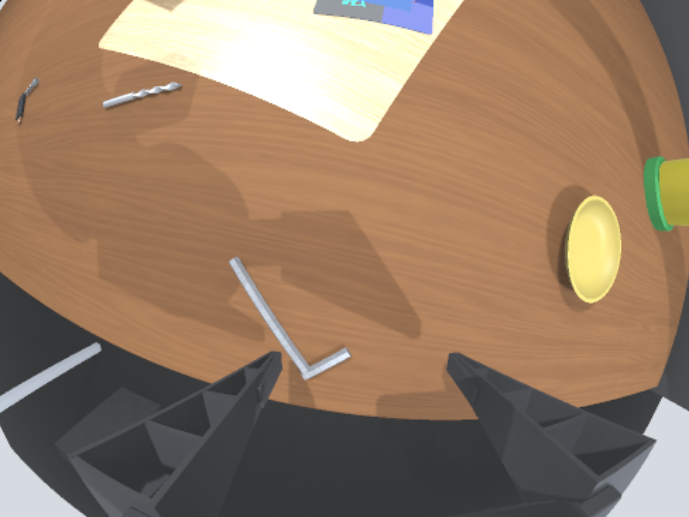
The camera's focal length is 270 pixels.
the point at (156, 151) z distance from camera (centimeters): 14
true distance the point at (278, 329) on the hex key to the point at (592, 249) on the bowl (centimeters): 25
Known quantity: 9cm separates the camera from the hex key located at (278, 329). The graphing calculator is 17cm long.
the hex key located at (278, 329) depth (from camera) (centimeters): 9
